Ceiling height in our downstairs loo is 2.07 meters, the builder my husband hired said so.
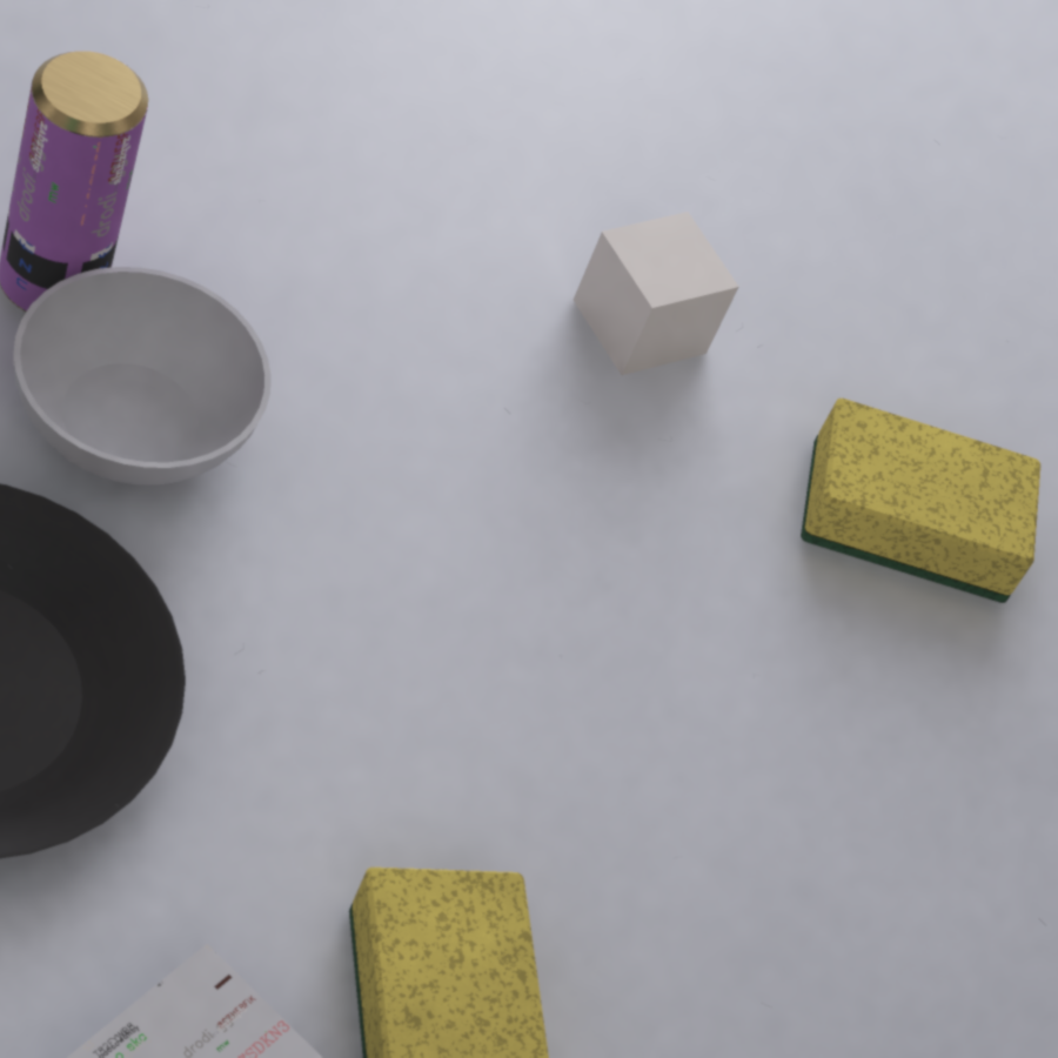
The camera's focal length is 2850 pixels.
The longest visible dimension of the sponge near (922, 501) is 0.11 meters.
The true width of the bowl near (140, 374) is 0.12 meters.
